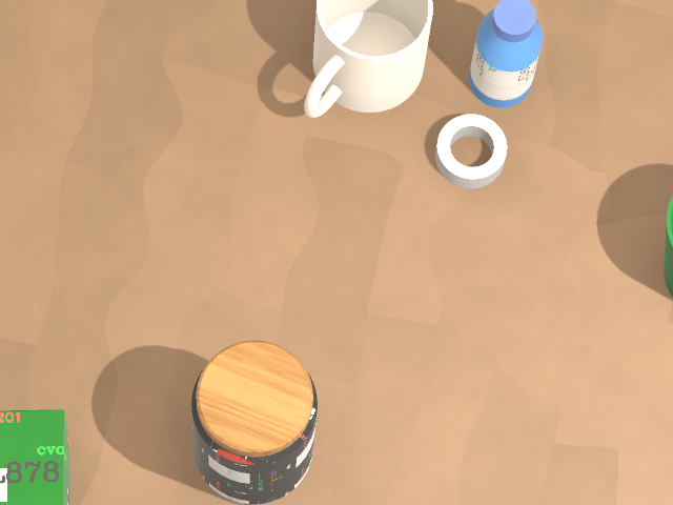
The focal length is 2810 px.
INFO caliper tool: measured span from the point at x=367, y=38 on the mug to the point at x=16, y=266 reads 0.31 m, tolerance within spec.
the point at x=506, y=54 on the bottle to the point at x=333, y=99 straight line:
0.14 m
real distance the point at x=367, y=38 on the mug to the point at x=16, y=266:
0.31 m
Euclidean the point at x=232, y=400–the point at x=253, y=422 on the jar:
0.02 m
